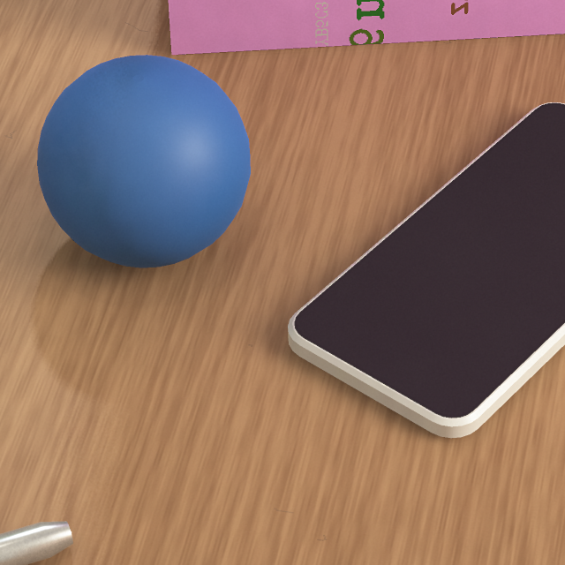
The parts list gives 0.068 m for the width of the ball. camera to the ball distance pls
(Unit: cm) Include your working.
Actual span ≈ 6.8 cm (given)
Endpoints: (63, 229), (225, 93)
Span in the image = √((225 − 63)² + (229 − 93)²) = 212 px
Focal length ≈ 2380 px
Depth = focal length × actual span ÷ span in the image = 2380 × 6.8 ÷ 212 = 76.3 cm
